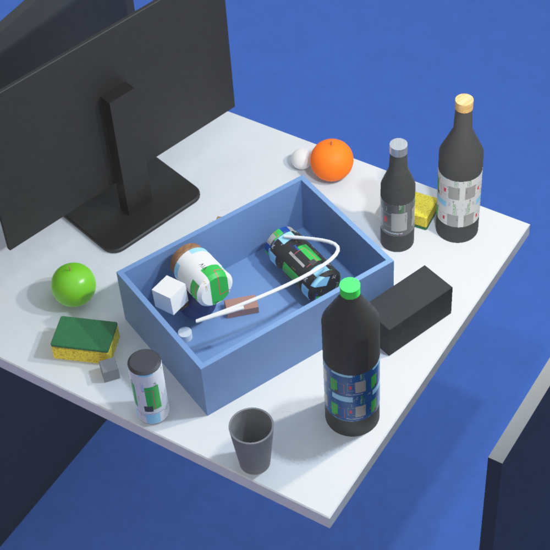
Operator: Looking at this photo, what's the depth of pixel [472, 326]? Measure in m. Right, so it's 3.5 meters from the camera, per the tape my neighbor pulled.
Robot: 3.5 meters
